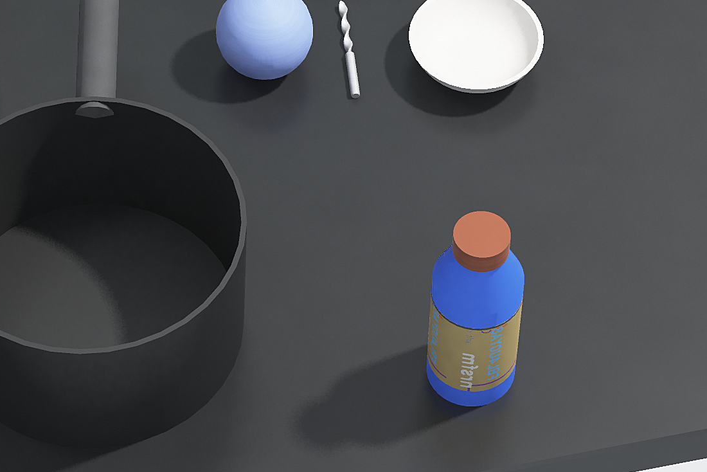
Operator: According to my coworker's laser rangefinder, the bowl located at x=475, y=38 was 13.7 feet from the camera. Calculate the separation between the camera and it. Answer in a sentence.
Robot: The camera is 13.7 feet from the bowl located at x=475, y=38.
